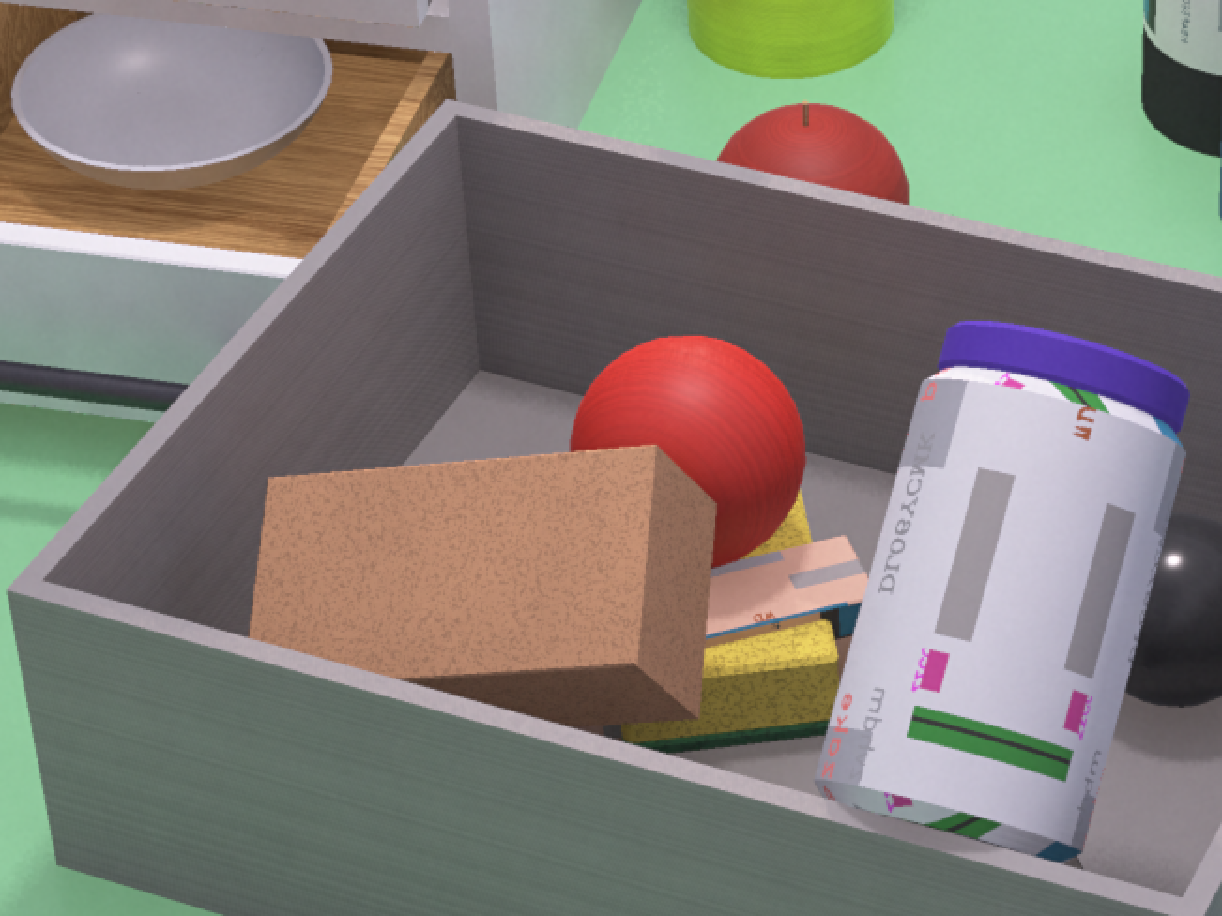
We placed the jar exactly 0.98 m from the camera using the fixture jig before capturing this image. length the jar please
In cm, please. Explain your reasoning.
Depth ≈ 98.0 cm (given)
Endpoints: (944, 830), (1077, 339)
Apparent size = √((1077 − 944)² + (830 − 339)²) = 509 px
Focal length ≈ 4310 px
Actual size = depth × apparent size ÷ focal length = 98.0 × 509 ÷ 4310 = 11.6 cm
